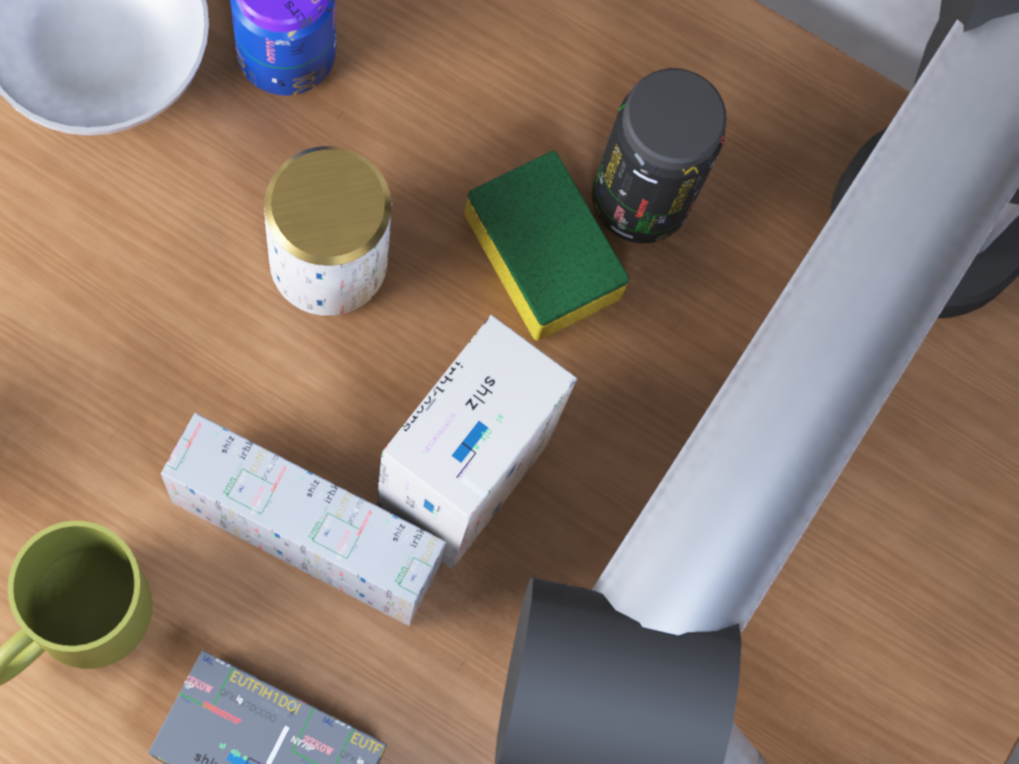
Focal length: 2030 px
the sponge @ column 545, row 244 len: 10.2 cm
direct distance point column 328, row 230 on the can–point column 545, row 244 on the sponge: 15.1 cm
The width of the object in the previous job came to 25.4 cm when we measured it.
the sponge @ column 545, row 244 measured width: 6.8 cm
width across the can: 7.1 cm
